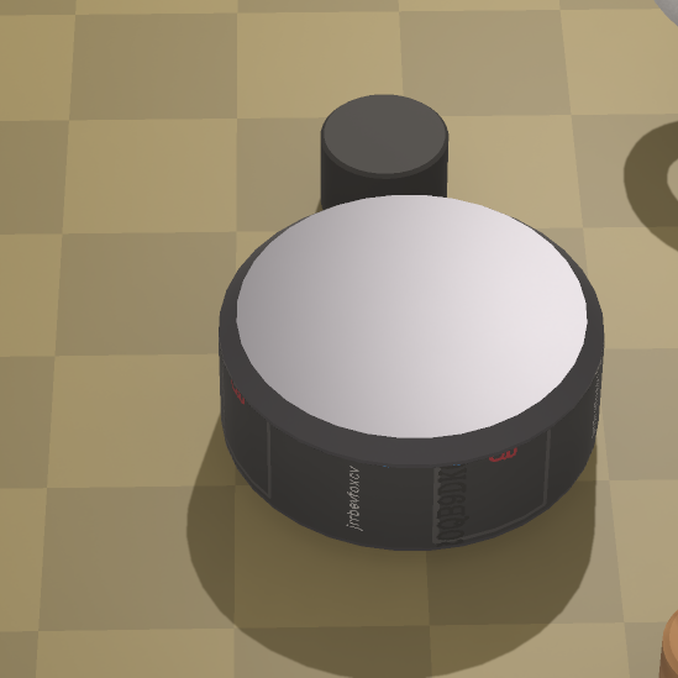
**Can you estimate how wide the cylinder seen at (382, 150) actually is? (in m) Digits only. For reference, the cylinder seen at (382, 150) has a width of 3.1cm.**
0.031

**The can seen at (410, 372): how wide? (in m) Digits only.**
0.084

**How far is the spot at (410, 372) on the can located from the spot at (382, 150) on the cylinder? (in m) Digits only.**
0.09

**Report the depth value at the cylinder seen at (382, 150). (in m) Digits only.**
0.828

